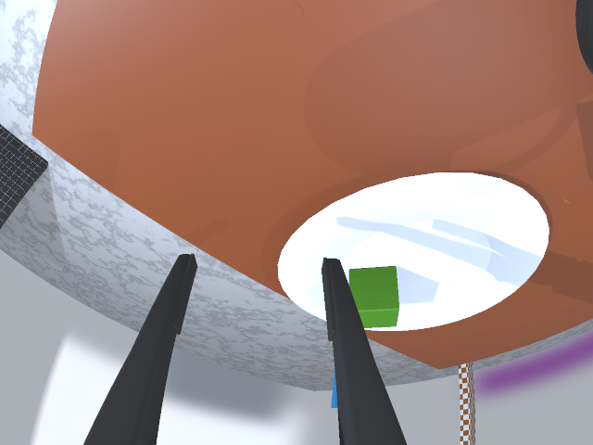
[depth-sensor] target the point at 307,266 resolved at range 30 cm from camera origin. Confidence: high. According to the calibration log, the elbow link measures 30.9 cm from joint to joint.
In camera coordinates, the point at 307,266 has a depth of 30 cm.
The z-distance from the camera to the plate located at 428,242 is 26.4 cm.
